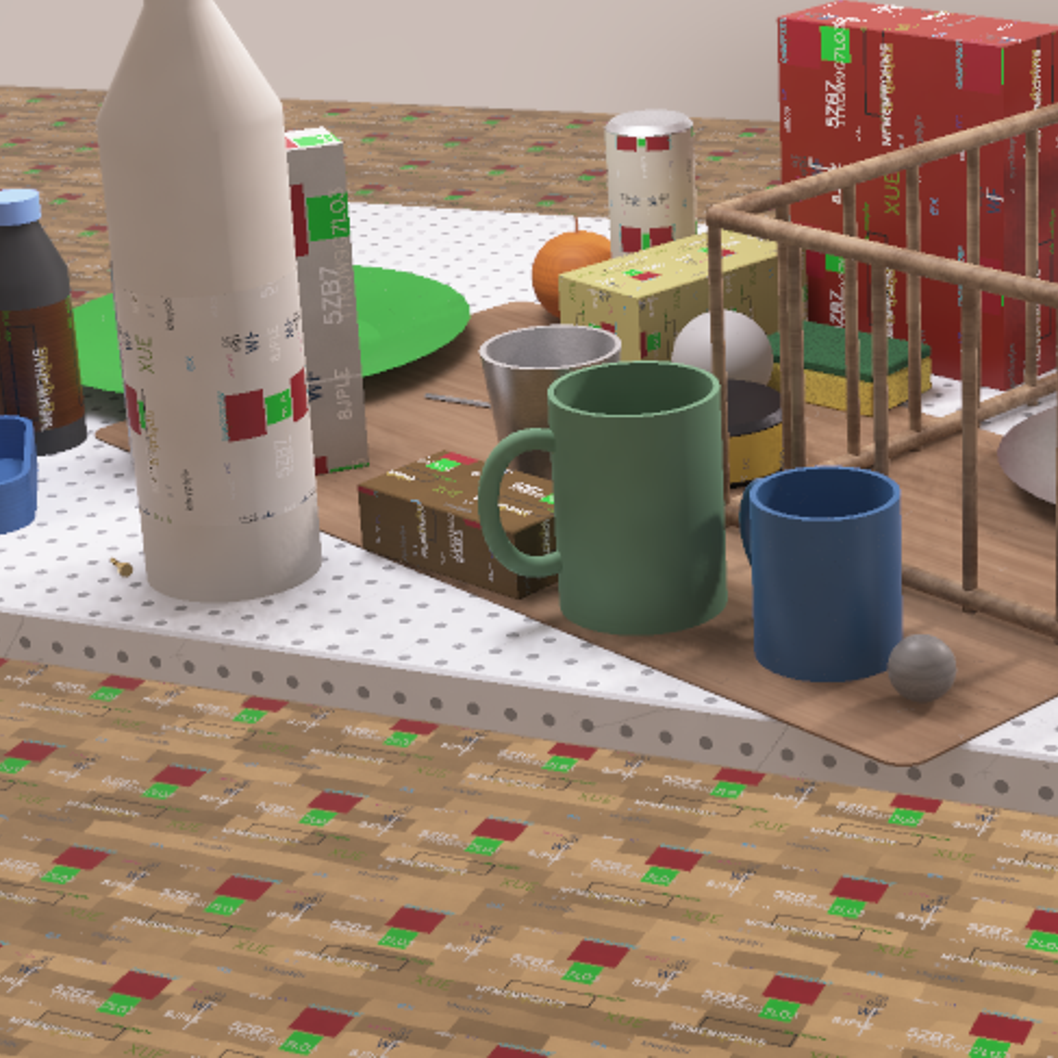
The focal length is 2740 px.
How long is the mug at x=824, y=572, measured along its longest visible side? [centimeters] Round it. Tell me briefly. Around 10 cm, longest side.
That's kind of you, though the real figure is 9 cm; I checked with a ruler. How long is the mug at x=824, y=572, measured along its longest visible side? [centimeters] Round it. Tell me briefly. 9 cm.
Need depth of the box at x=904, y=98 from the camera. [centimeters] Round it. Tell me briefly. 139 cm from the camera.
